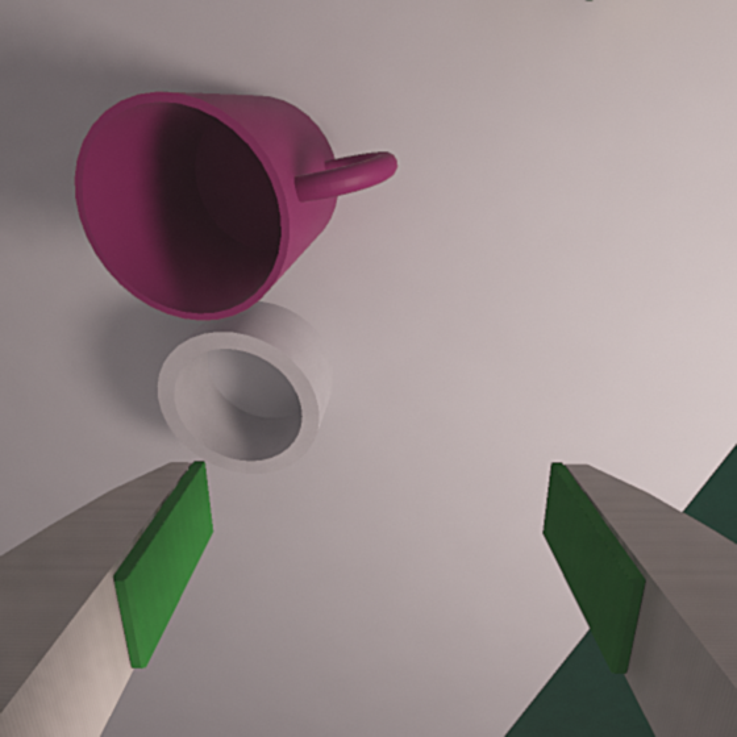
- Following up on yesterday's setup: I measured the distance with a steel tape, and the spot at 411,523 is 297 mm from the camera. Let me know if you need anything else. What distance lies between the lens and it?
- It's 297 mm away.
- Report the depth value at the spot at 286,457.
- Depth: 237 mm.
